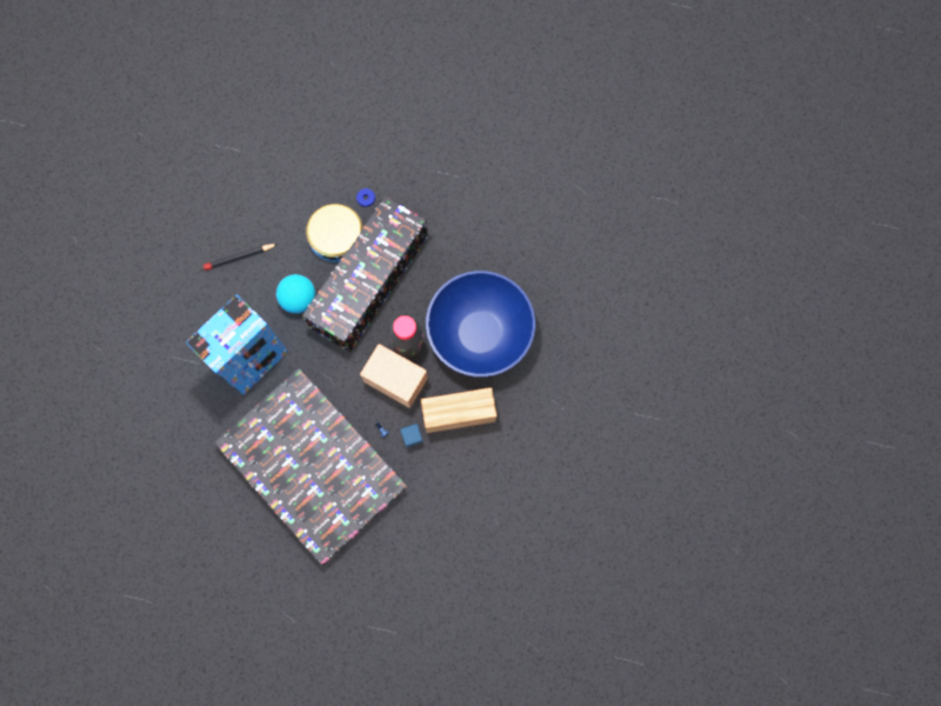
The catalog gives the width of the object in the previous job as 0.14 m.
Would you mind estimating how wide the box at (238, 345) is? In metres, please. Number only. 0.09
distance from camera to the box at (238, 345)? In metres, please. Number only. 1.21
